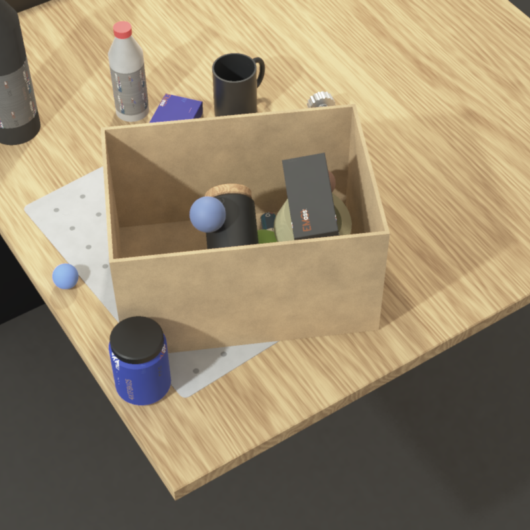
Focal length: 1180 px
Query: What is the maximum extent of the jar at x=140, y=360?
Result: 13 centimetres
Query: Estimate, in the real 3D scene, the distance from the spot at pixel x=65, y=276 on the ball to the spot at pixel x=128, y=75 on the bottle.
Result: 39 centimetres
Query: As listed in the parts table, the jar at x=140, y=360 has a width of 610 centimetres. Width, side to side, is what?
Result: That 610 centimetres doesn't fit this picture. I'd estimate 8 centimetres.
